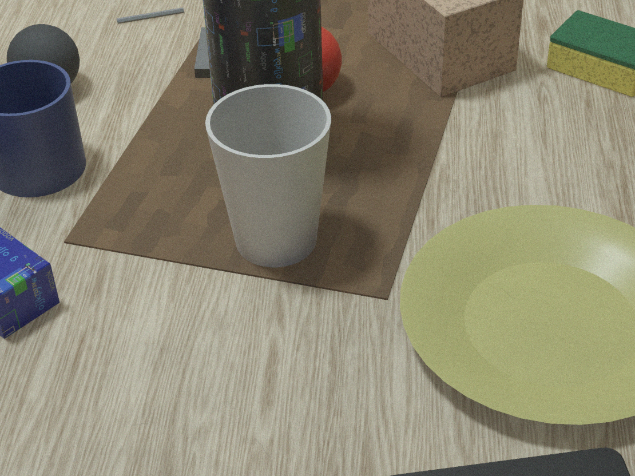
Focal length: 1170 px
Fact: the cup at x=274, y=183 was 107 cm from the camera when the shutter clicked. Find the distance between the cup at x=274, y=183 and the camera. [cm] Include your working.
Distance from the camera ≈ 107.0 cm (as stated)
Answer: 107.0 cm
